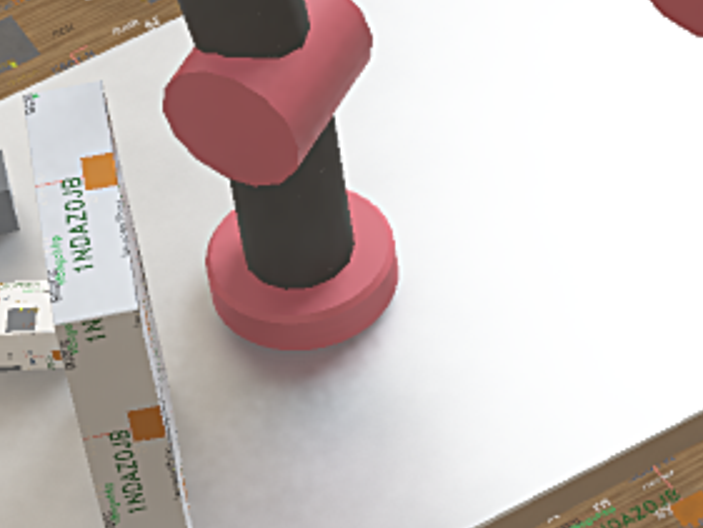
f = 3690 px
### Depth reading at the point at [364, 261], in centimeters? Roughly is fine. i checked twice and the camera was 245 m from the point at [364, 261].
About 245 cm, going by the photo. Is 245 m a typo?

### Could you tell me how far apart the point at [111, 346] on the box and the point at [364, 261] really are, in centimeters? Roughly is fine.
35 cm

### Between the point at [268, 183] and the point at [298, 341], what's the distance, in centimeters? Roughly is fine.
14 cm

